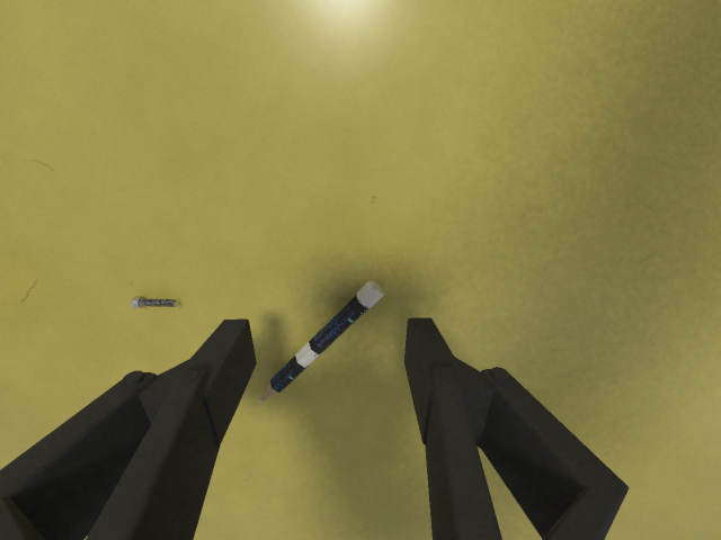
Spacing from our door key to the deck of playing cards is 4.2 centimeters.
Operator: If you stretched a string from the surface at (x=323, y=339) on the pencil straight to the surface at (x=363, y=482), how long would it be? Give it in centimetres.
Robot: 13.8 centimeters
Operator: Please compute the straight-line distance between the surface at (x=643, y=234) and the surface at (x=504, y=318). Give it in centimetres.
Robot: 7.5 centimeters
